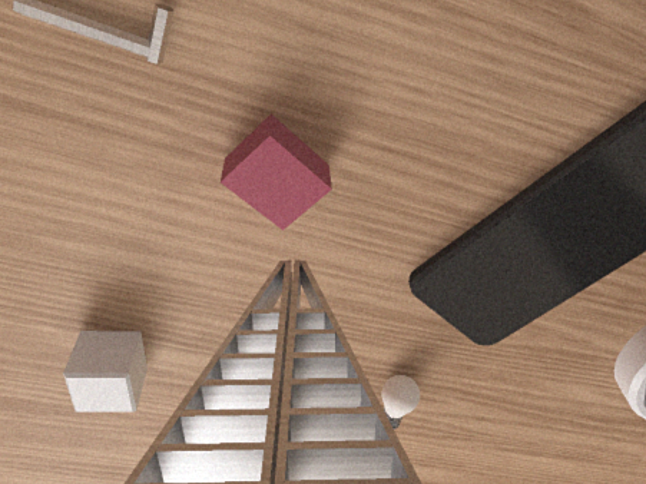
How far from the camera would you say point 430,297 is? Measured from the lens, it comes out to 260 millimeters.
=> 260 millimeters.
